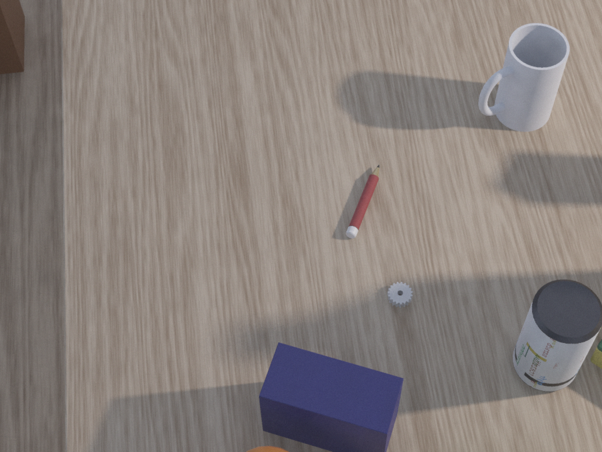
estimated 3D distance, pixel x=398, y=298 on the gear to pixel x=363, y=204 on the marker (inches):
5
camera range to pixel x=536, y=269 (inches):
45
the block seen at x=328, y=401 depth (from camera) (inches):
39
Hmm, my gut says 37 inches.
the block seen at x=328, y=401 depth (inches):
39
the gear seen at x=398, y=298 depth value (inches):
44
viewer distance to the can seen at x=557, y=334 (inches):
38
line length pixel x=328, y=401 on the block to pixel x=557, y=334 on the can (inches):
9
